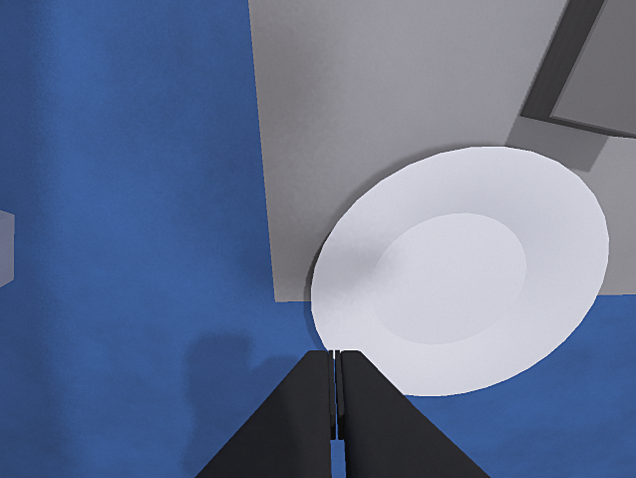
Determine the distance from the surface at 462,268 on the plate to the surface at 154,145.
187 millimetres
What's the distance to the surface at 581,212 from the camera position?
153 millimetres
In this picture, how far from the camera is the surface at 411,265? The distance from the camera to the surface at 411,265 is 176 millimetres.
176 millimetres
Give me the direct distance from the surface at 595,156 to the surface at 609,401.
214 millimetres
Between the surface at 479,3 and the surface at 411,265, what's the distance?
130 millimetres
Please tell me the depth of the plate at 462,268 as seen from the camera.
177 millimetres
